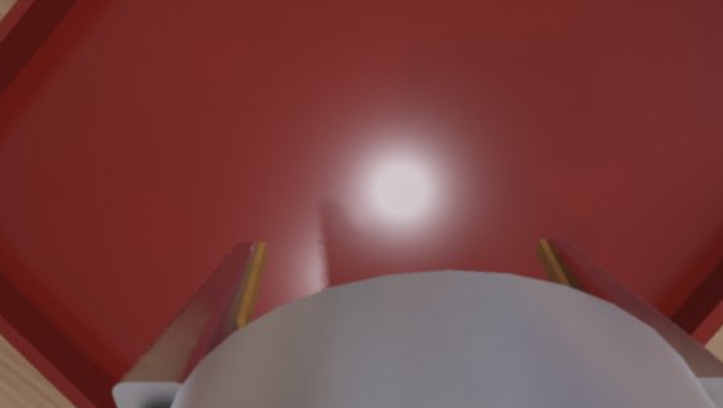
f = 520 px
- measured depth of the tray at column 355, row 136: 8.2 in
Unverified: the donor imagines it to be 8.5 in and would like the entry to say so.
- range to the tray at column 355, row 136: 8.2 in
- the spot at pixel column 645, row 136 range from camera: 7.9 in
